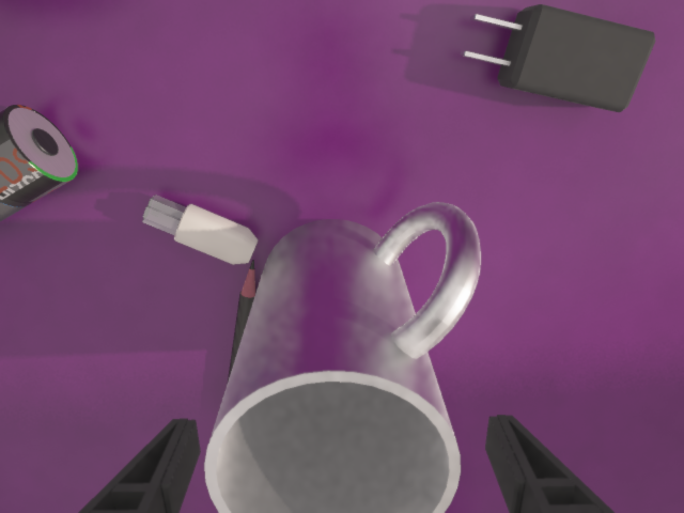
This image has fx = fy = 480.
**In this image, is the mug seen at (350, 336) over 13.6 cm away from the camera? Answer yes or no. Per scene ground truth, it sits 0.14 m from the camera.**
Yes

